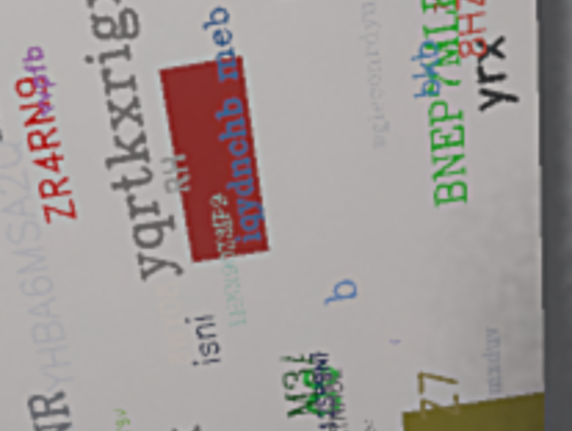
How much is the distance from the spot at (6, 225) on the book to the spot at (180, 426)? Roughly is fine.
approximately 4cm
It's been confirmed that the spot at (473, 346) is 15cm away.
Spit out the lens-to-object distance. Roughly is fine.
15cm
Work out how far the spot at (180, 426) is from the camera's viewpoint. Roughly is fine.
approximately 15cm
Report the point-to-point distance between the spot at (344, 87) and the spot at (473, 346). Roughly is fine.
approximately 4cm
